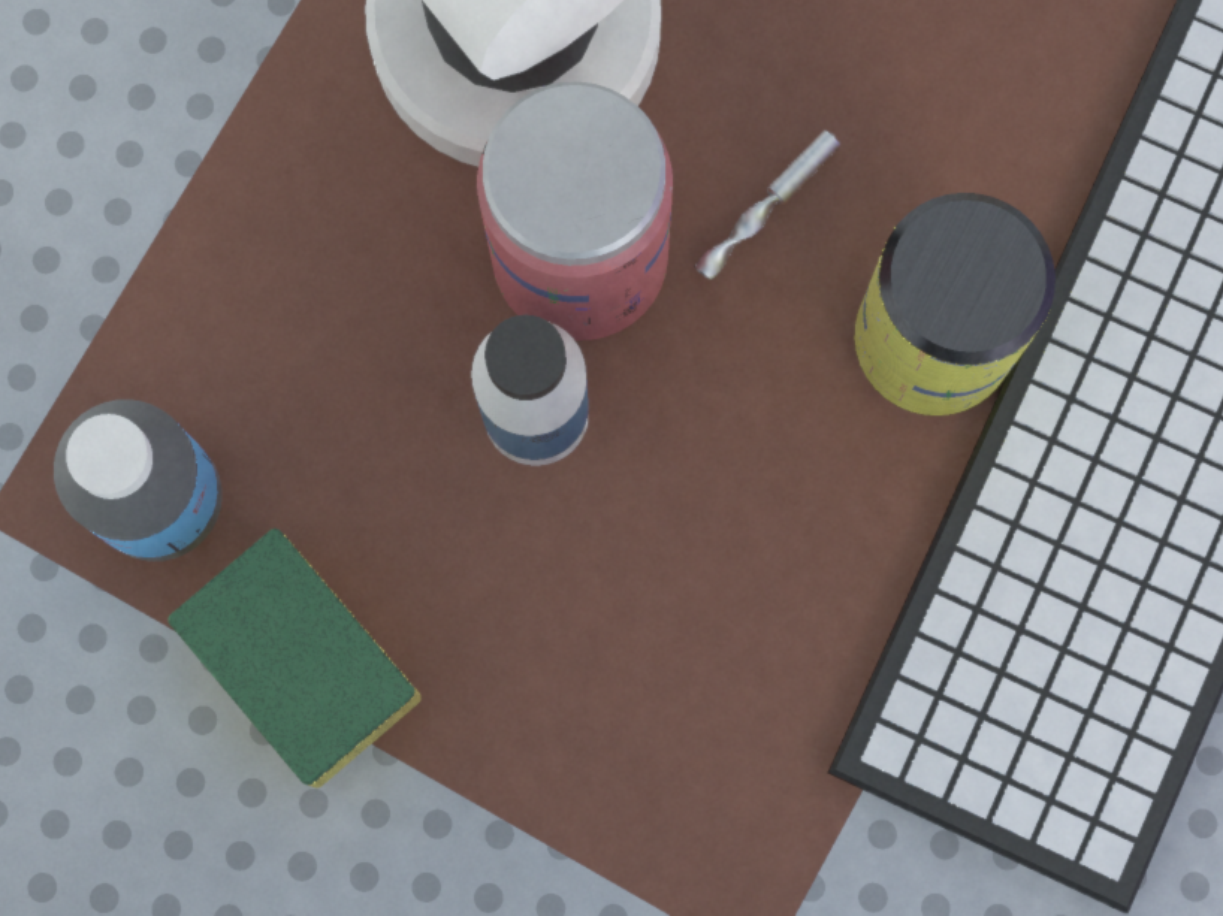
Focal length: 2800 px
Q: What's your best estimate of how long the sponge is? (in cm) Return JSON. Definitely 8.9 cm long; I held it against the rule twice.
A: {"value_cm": 8.9}
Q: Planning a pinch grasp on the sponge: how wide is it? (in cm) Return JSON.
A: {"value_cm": 5.6}
